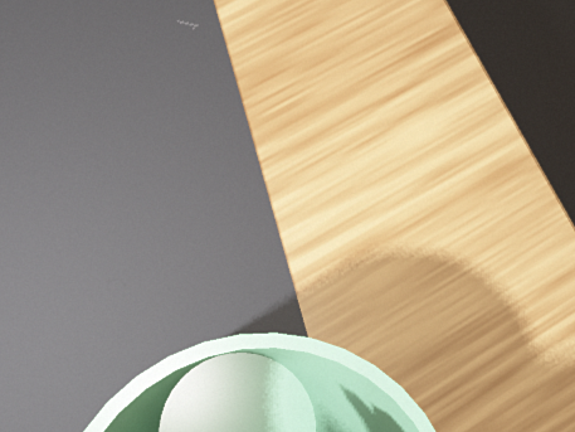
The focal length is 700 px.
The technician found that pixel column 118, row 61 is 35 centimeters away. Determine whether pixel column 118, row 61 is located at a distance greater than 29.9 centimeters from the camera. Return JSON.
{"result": true}
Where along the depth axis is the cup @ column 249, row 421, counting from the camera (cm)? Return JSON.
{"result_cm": 33.9}
